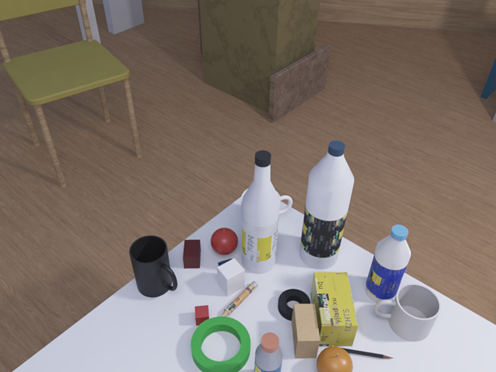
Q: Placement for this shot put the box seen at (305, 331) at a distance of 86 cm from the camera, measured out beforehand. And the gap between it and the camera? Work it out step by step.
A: Depth = 86.0 cm (as stated)
No estimate is needed, so the answer is 86.0 cm.
